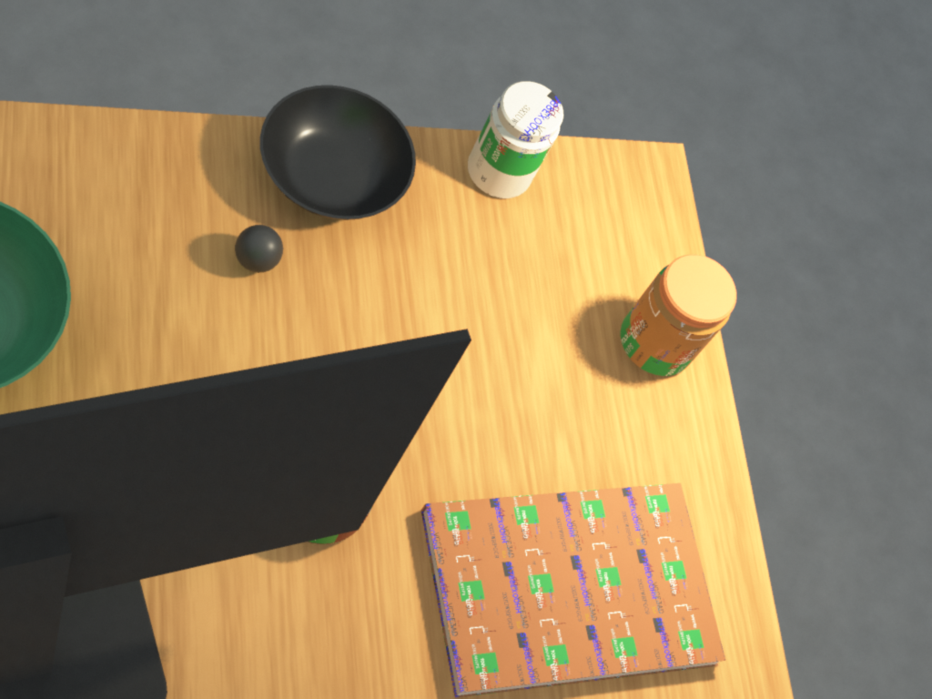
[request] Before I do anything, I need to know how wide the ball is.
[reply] My estimate is 0.04 m.
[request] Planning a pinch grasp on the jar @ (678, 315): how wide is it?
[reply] Around 0.07 m across.
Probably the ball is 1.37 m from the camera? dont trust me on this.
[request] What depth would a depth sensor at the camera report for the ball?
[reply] Close to 1.42 m.
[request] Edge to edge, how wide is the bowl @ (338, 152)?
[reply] 0.14 m wide.
